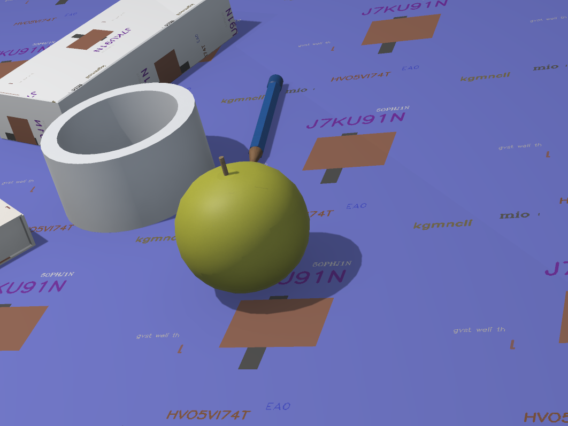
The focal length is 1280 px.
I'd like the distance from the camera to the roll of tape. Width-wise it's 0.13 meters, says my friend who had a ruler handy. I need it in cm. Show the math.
Actual size ≈ 13.0 cm (as stated)
Endpoints: (54, 183), (204, 133)
Size in the image = √((204 - 54)² + (183 - 133)²) = 158 px
Depth = focal length × actual size / size in the image = 1280 × 13.0 / 158 = 105.3 cm
